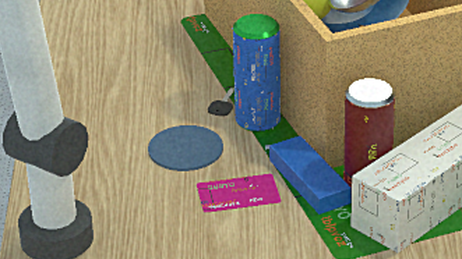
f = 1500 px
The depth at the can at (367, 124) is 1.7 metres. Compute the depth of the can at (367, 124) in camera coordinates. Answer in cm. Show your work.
Depth = 170.0 cm (from the question)
There's nothing to calculate: the depth is 170.0 cm.
